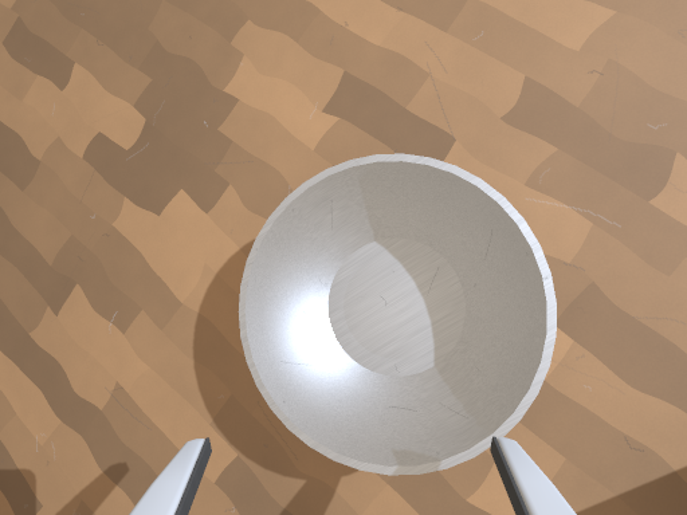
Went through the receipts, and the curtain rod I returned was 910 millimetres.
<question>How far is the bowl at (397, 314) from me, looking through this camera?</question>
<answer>182 millimetres</answer>
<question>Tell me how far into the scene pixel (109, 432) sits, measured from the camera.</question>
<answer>220 millimetres</answer>
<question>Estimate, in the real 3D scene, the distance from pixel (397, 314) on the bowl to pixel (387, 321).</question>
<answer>6 millimetres</answer>
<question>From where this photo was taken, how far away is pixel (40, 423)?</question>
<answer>232 millimetres</answer>
